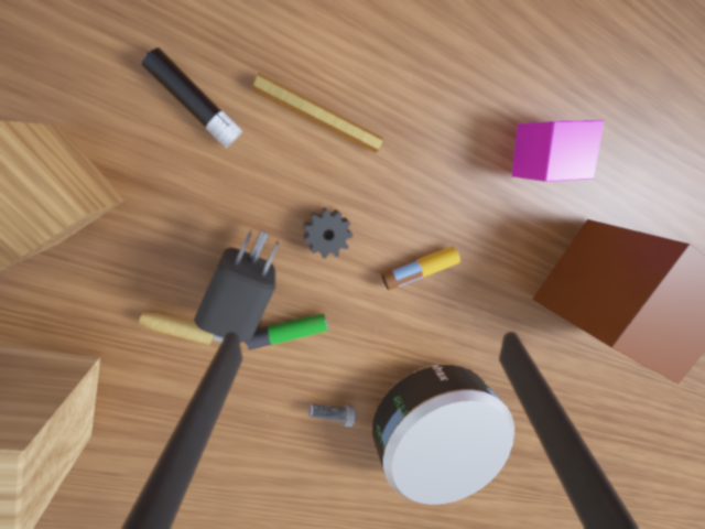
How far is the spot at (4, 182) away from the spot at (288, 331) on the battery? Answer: 0.128 m
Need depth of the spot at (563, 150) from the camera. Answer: 0.174 m
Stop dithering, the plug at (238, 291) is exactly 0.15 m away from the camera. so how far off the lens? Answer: 0.15 m
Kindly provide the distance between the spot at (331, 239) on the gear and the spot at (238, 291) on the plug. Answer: 0.053 m
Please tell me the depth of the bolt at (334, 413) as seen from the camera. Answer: 0.215 m
